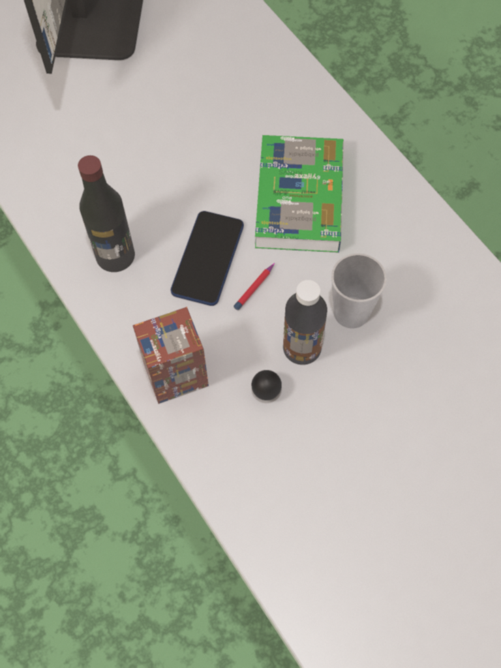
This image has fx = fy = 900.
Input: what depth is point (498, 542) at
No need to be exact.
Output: 1.17 m
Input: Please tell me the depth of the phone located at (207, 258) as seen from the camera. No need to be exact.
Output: 1.35 m
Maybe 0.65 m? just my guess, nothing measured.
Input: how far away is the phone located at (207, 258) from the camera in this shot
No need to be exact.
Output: 1.35 m
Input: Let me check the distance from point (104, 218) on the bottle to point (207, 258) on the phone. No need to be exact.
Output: 0.19 m
